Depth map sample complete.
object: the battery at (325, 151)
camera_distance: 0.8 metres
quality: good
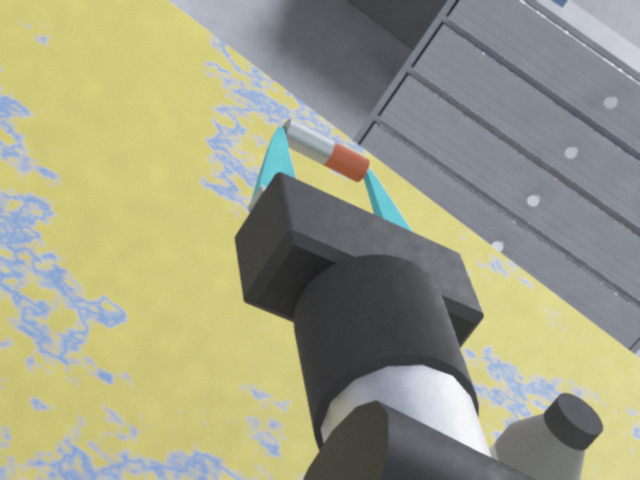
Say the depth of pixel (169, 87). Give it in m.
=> 1.13 metres
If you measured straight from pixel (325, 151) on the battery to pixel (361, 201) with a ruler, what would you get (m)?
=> 0.36 metres
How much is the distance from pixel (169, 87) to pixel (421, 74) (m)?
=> 1.99 metres
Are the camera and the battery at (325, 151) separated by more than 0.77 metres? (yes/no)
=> yes
